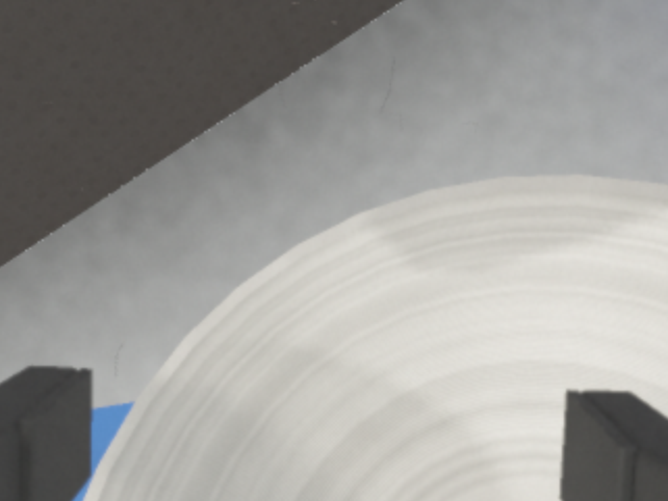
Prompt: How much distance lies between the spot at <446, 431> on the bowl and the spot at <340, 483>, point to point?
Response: ~1.1 in.

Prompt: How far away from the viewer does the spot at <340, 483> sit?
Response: ~7.1 in.

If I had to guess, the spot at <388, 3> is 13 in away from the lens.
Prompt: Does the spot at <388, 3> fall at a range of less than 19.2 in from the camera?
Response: No.

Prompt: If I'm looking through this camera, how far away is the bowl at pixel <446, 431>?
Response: ~7.2 in.

